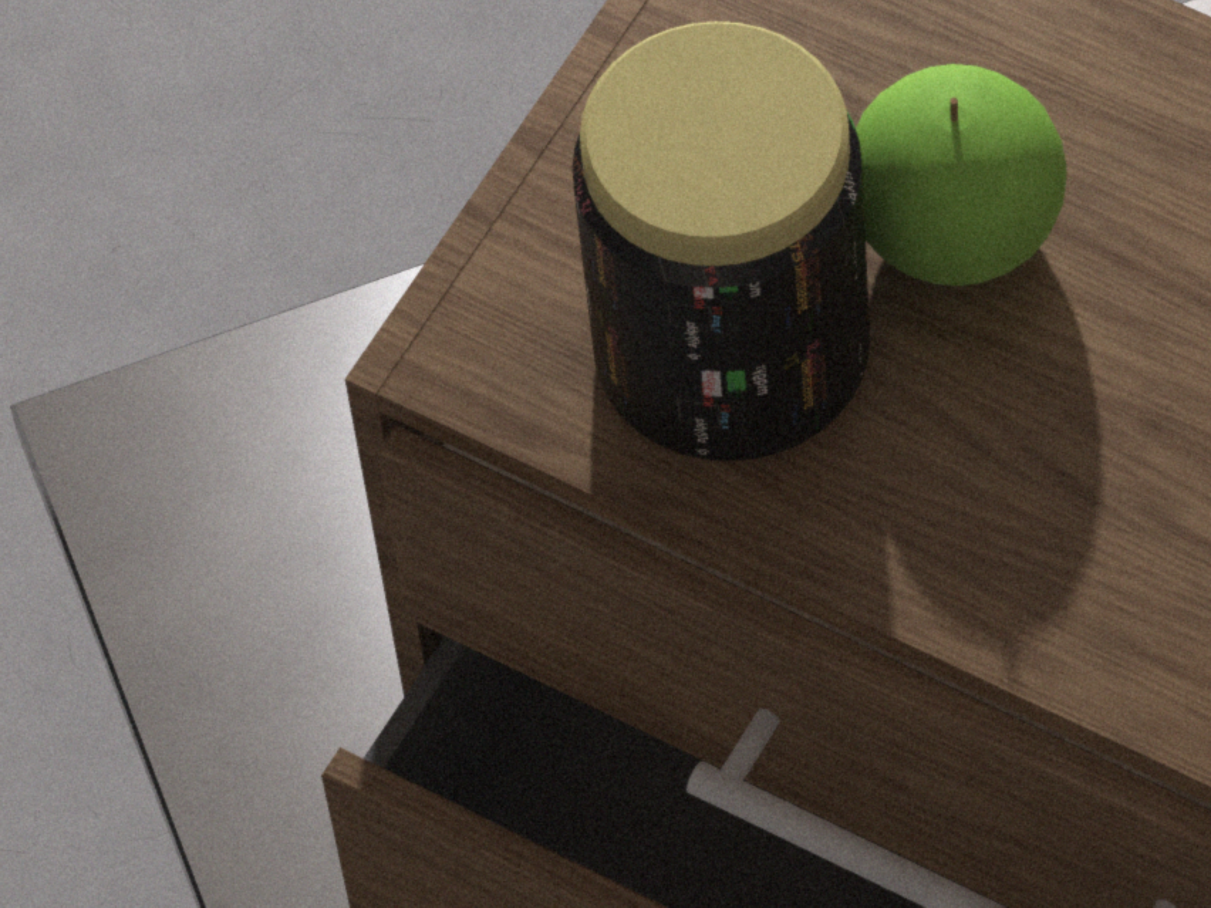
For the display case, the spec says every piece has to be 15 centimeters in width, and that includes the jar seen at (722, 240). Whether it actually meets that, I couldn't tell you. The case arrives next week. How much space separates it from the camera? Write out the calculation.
Physical span ≈ 8.7 cm
Edges: (581, 257), (865, 225)
Span in pixels = √((865 - 581)² + (257 - 225)²) = 286 px
Focal length ≈ 6230 px
Distance from the camera = focal length · physical span / span in pixels = 6230 · 8.7 / 286 = 189.5 cm
